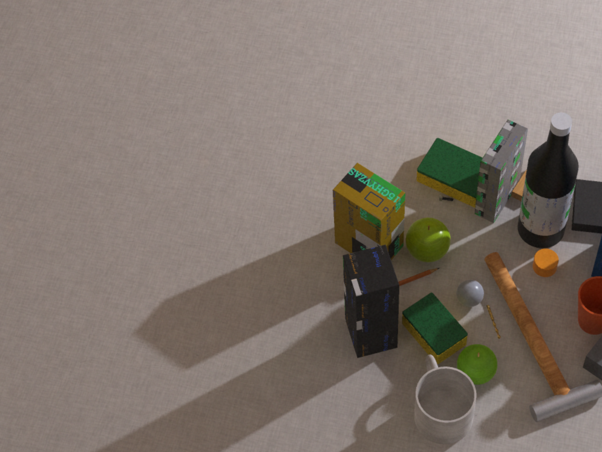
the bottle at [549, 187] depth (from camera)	7.1 ft
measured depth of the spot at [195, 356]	7.4 ft
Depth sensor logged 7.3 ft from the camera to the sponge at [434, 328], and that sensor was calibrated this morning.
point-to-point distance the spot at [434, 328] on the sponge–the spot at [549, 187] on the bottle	0.9 ft
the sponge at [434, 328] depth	7.3 ft
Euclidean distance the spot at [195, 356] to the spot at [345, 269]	1 ft
